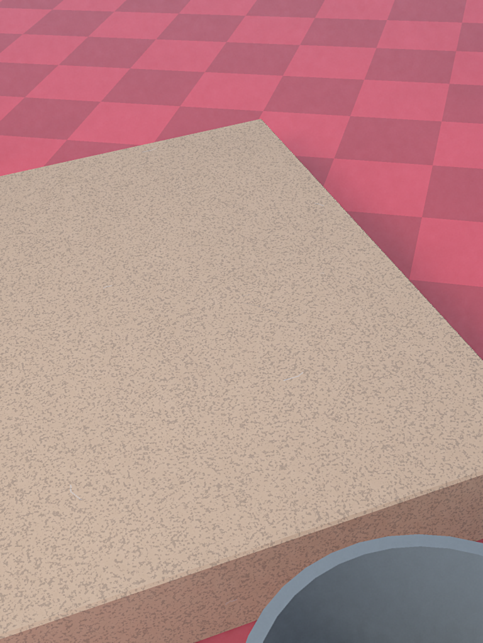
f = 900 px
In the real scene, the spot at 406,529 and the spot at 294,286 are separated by 10.8 centimetres, point to point.
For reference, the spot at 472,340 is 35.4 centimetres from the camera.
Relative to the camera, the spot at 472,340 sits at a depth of 35.4 centimetres.
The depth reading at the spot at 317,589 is 17.6 centimetres.
